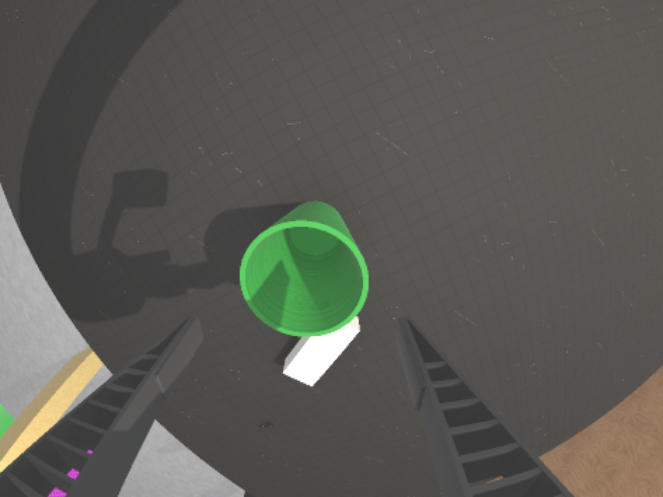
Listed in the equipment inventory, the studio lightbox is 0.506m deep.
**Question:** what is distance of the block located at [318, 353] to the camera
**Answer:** ~0.264m

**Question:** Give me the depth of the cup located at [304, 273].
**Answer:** ~0.224m

